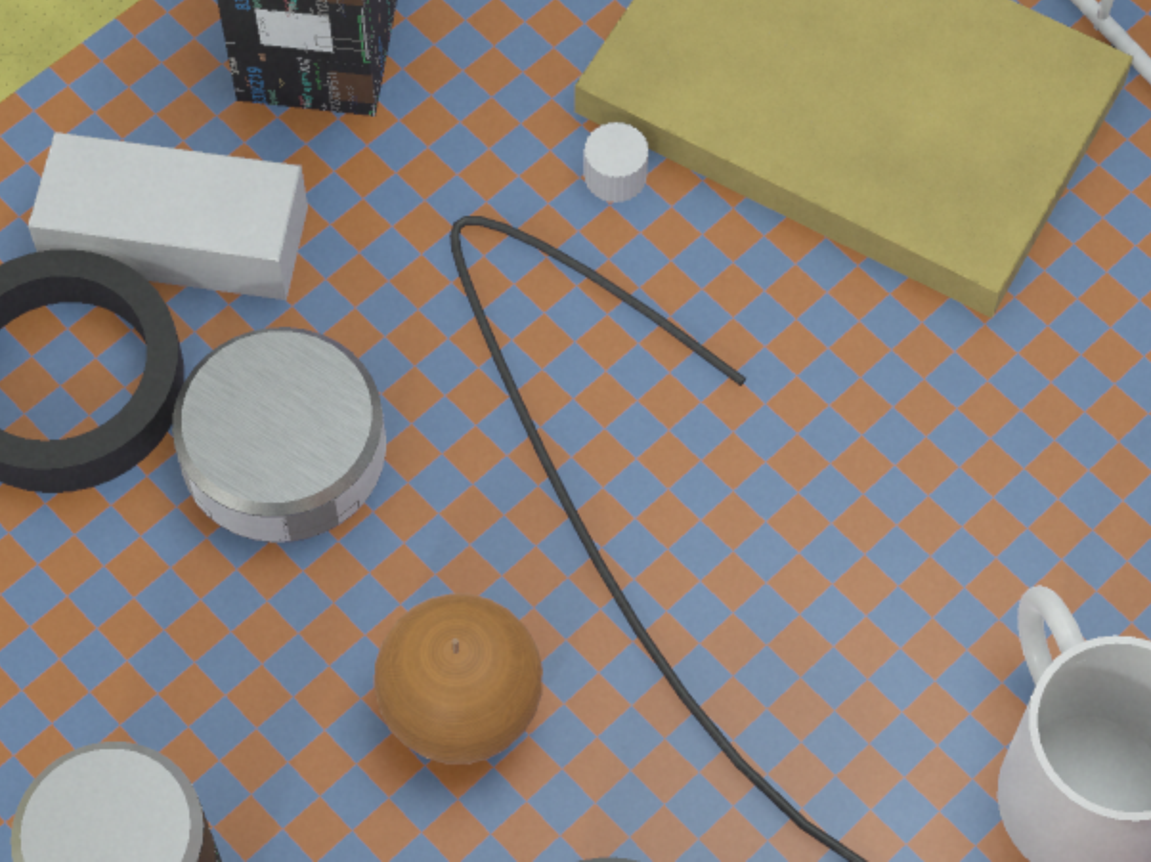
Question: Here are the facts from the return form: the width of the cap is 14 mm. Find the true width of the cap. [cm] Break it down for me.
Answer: Actual span ≈ 1.4 cm (your figure)
Answer: 1.4 cm
